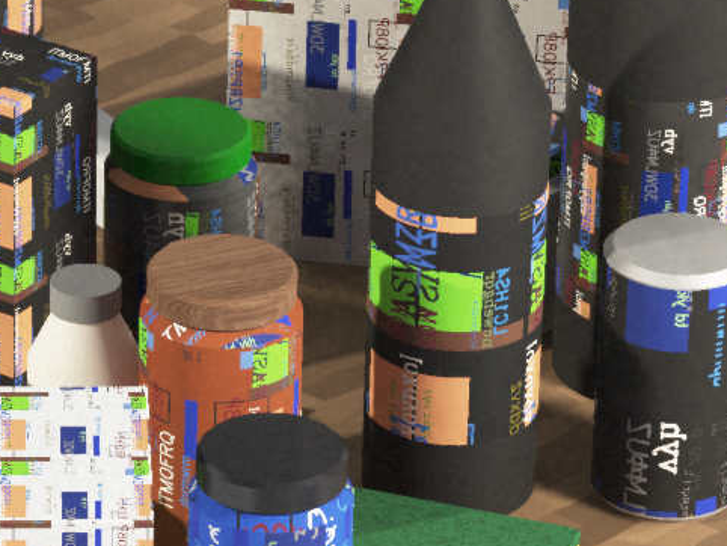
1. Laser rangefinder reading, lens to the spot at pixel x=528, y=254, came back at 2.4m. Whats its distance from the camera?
2.4m
